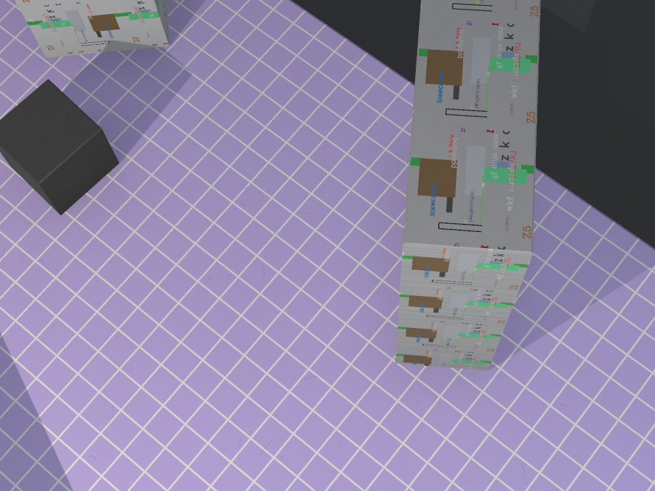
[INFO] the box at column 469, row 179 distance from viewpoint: 50.5cm
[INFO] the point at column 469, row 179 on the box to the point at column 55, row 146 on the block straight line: 30.5cm
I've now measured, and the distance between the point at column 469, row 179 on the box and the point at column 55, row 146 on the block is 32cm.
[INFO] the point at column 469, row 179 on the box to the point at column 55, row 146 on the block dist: 32cm
